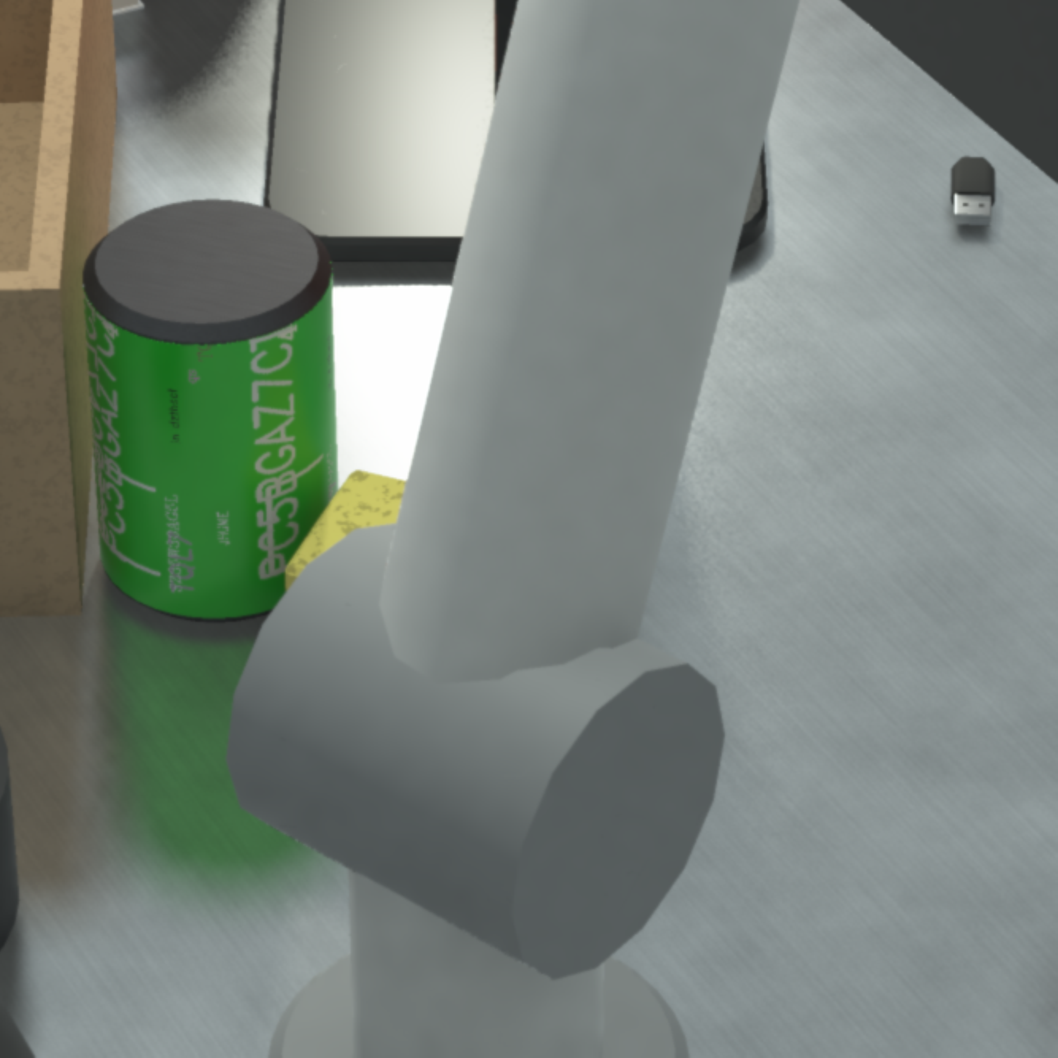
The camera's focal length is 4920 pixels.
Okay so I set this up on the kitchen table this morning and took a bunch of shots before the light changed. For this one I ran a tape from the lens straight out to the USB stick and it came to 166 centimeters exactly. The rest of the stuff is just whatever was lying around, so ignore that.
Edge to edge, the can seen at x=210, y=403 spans 7 centimeters.
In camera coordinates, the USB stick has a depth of 166 centimeters.
